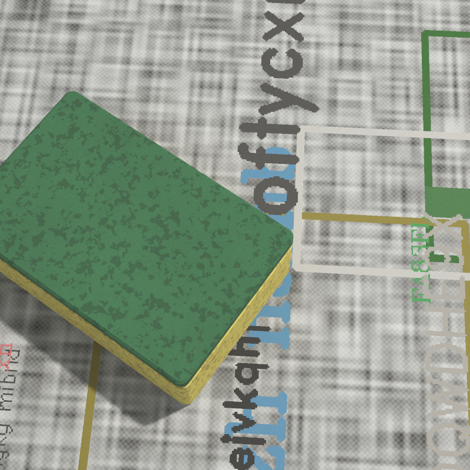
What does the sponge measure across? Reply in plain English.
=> The sponge has a width of 2.9 inches.
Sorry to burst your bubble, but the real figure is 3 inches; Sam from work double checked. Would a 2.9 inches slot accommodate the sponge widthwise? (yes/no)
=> No.
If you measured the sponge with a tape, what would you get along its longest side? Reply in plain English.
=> The span of the sponge along its longest direction is 4.5 inches.
